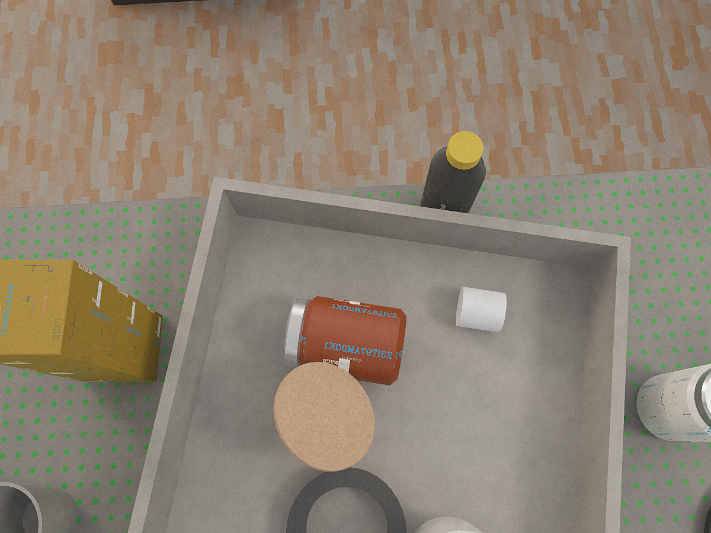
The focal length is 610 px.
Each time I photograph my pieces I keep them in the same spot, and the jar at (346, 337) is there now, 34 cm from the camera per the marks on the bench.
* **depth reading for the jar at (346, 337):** 34 cm
